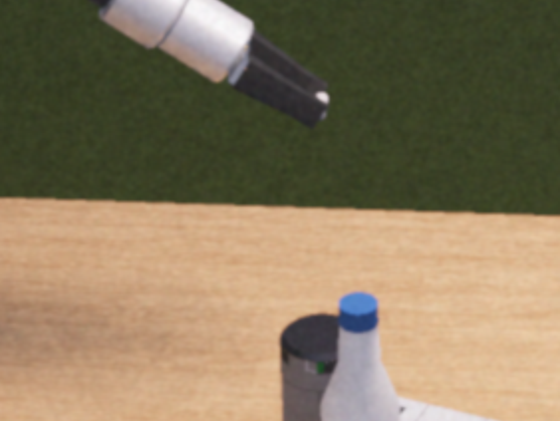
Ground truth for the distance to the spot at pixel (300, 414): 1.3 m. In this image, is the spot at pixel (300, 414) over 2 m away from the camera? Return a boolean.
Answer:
False
